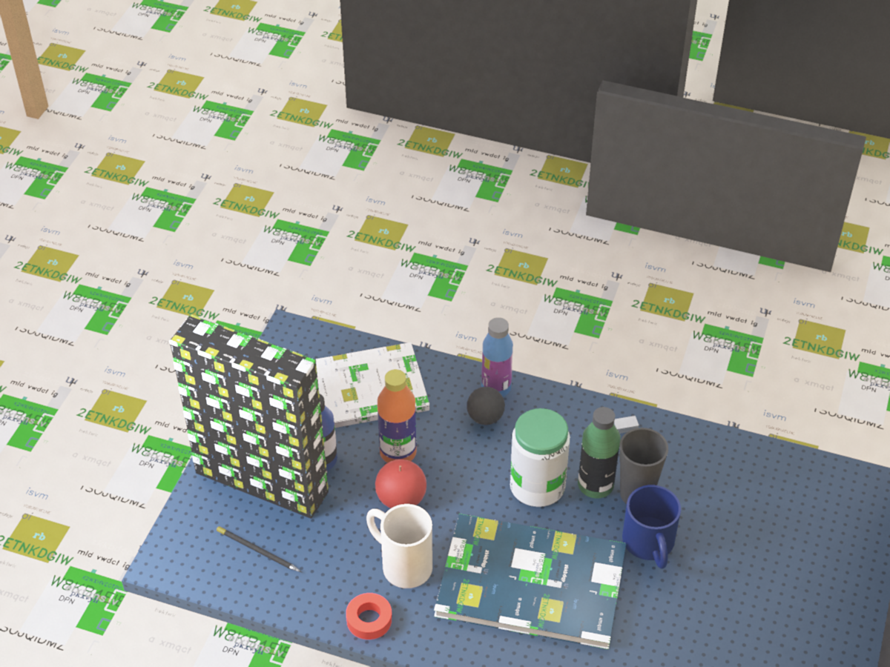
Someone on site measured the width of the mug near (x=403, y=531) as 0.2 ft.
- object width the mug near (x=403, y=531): 0.2 ft.
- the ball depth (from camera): 6.8 ft.
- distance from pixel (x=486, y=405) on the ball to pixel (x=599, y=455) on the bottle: 0.6 ft.
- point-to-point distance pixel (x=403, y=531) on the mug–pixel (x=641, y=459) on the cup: 1.1 ft.
